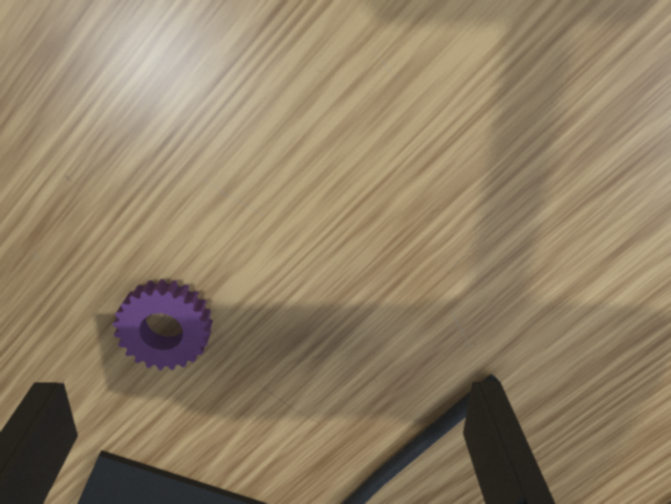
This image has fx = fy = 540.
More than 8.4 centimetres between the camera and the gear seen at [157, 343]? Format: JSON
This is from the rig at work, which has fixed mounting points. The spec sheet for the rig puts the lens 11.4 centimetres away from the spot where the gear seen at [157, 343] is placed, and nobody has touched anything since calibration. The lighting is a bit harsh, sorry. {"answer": true}
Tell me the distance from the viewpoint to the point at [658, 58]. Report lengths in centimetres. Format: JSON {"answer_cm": 9.8}
